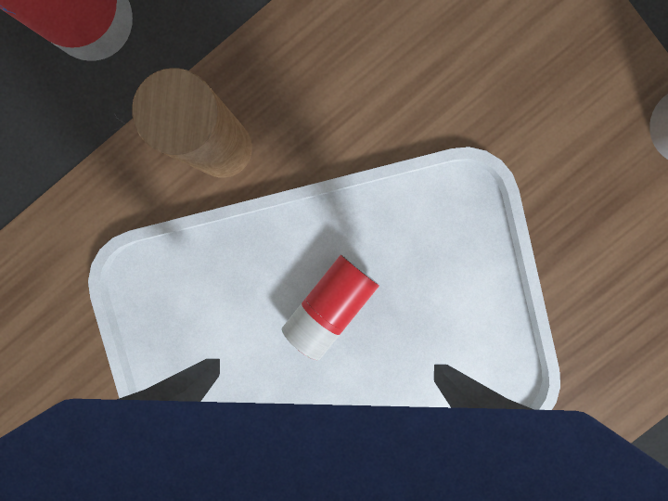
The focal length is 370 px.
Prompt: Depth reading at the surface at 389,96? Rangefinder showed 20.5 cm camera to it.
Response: 20.5 cm

